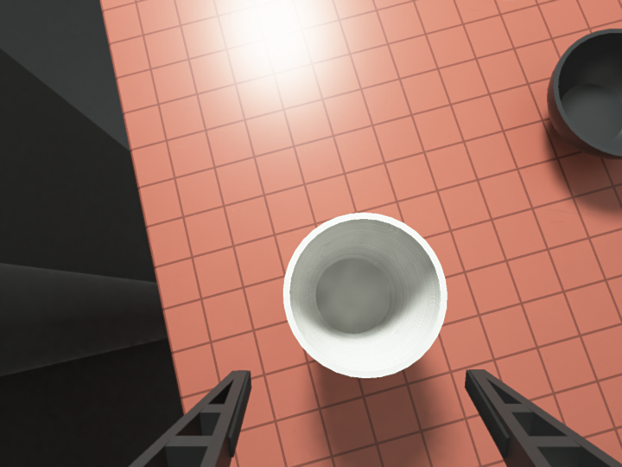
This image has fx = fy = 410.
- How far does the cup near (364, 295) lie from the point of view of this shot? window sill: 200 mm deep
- Roughly 265 mm.
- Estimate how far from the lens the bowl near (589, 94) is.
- Roughly 285 mm.
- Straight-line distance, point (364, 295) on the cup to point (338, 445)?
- Roughly 95 mm.
